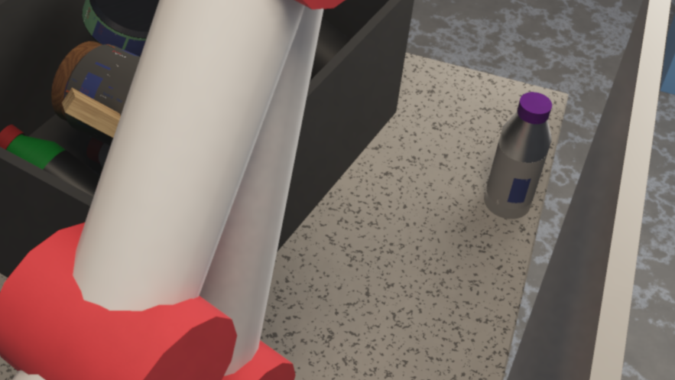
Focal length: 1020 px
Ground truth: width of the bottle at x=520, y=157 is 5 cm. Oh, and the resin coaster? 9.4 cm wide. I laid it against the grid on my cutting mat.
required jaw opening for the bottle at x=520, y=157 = 5 cm
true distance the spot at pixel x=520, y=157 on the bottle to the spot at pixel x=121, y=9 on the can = 42.9 cm
